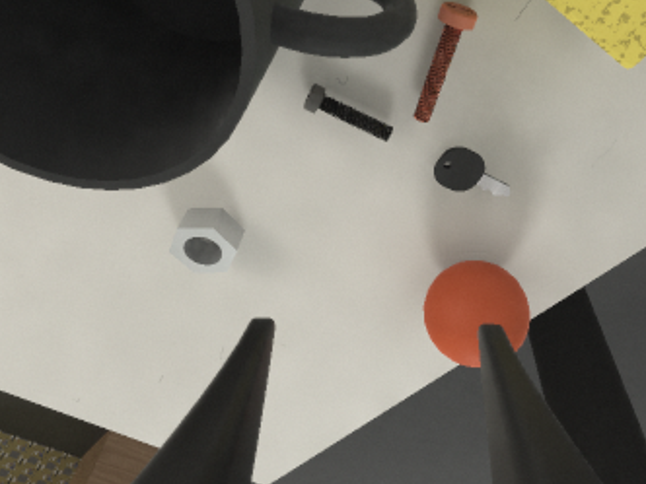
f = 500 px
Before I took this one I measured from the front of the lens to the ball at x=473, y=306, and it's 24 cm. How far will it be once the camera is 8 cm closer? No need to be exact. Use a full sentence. That comes to 16 cm.
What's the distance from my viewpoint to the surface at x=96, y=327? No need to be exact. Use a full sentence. Seen from the camera, the surface at x=96, y=327 lies at a depth of 36 cm.
